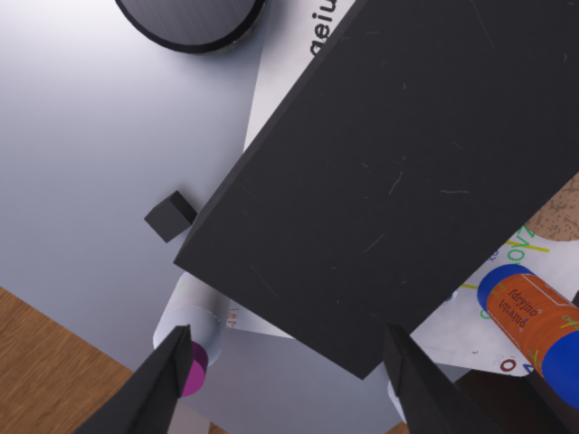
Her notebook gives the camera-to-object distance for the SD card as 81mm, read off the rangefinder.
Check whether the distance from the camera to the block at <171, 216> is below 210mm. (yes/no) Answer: no
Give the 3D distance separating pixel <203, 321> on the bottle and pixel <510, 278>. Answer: 219mm
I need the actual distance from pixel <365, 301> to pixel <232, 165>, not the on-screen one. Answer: 126mm
